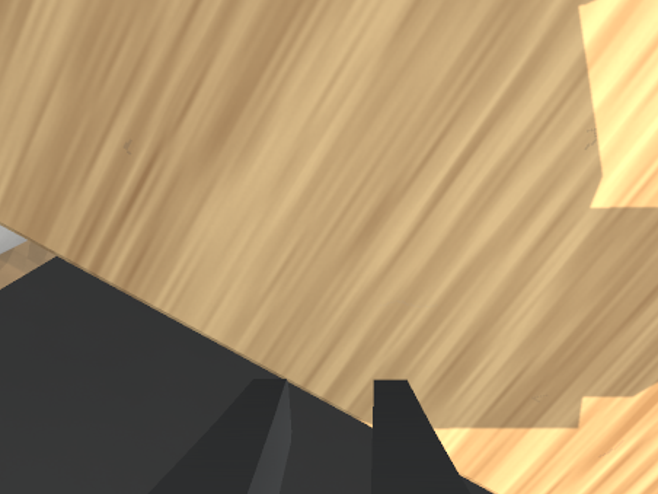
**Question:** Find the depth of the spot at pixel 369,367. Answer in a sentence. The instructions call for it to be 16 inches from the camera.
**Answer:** In camera coordinates, the spot at pixel 369,367 has a depth of 4 inches.

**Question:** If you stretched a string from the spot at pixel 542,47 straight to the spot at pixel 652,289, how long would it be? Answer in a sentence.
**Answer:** In the real scene, the spot at pixel 542,47 and the spot at pixel 652,289 are separated by 2 inches, point to point.

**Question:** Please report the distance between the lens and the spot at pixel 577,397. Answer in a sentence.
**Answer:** The range from the camera to the spot at pixel 577,397 is 4 inches.

